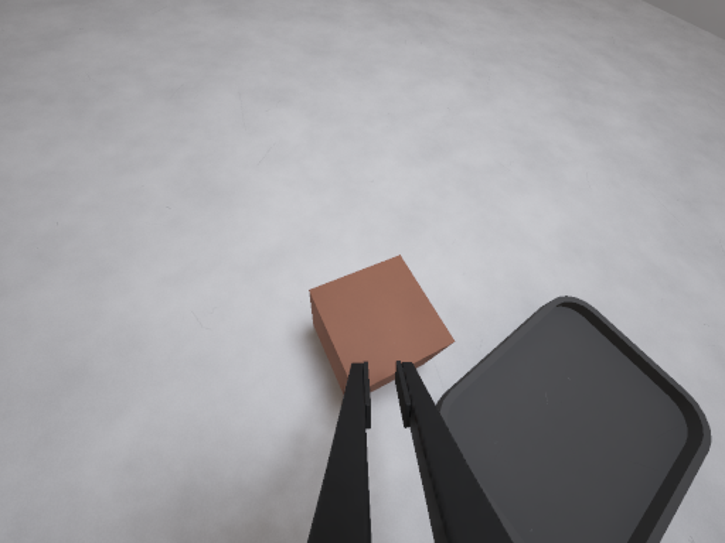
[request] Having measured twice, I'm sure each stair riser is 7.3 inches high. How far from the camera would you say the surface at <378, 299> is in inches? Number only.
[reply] 5.7
